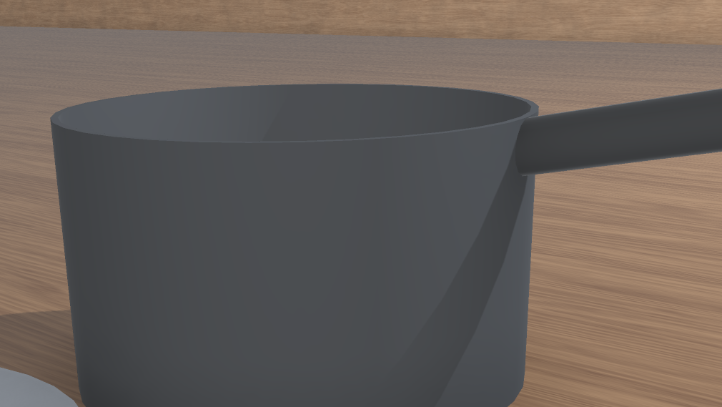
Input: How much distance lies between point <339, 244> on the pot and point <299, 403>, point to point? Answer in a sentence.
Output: Going straight from point <339, 244> on the pot to point <299, 403> covers 5.9 cm.
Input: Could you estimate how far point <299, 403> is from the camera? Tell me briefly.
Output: The camera sees point <299, 403> at a depth of 37.1 cm.
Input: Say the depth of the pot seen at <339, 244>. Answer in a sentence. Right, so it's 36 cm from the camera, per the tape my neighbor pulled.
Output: Seen from the camera, the pot seen at <339, 244> lies at a depth of 36 cm.
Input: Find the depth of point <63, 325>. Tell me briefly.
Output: Along the camera's viewing axis, point <63, 325> is 53.2 cm out.
